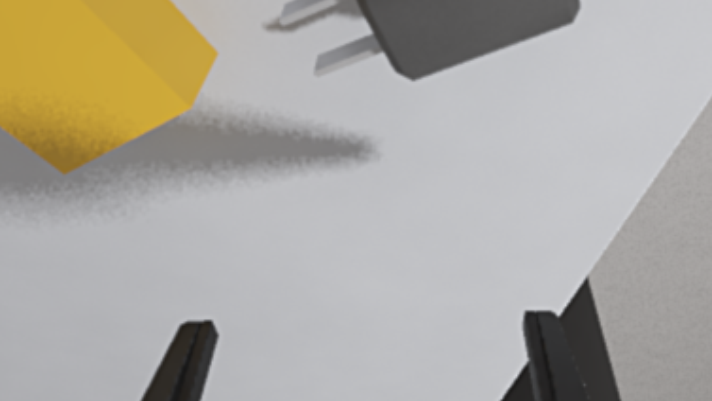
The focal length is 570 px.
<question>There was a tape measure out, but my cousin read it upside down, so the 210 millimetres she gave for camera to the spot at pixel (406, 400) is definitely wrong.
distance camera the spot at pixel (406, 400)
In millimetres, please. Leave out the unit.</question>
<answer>251</answer>
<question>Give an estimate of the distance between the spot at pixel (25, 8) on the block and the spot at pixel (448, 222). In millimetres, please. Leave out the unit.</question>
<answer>114</answer>
